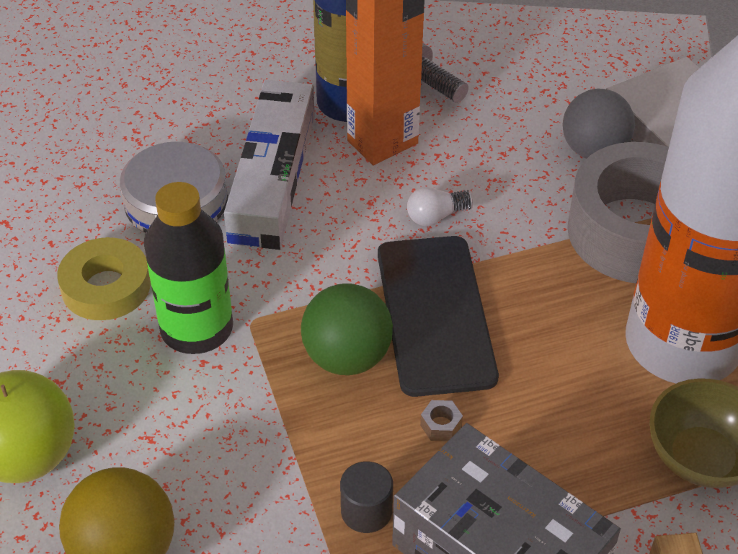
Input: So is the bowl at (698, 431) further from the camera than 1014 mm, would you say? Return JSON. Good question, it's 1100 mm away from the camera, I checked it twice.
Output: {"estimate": true}
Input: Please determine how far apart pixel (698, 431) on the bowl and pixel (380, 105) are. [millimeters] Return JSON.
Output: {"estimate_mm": 433}
